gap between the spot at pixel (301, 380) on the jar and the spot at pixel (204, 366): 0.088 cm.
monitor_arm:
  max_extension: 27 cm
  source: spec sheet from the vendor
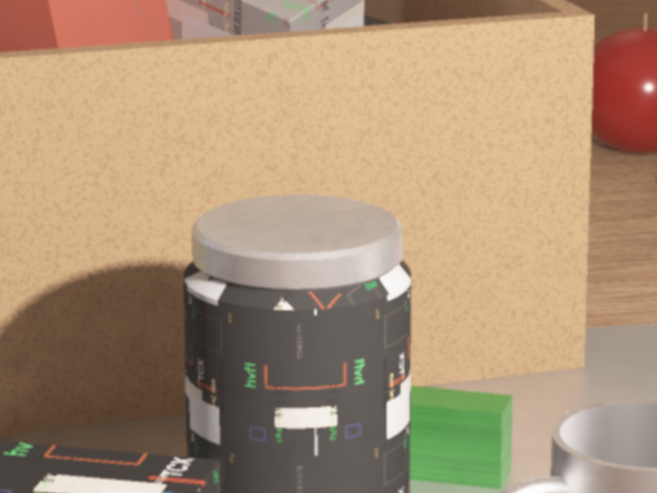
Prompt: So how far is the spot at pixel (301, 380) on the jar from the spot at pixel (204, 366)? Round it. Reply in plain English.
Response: It looks closer to 4 cm, so I'd double-check that 0.088 cm.

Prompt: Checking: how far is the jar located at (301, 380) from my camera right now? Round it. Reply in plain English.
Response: Roughly 97 cm.

